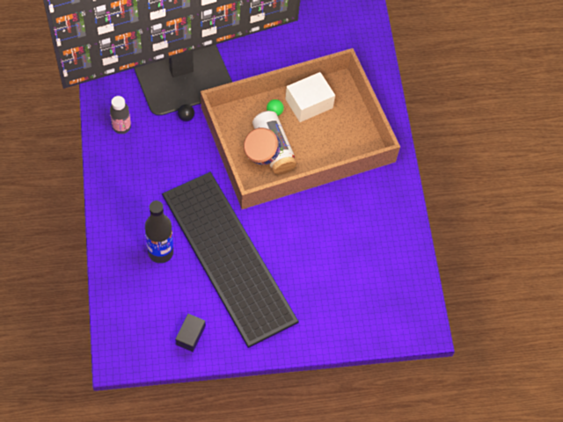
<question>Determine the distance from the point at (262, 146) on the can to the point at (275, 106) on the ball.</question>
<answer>Approx. 0.15 meters.</answer>
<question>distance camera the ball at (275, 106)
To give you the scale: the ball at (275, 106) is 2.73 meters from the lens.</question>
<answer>2.73 meters.</answer>
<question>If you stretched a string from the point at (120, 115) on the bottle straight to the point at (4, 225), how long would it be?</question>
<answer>Approx. 0.8 meters.</answer>
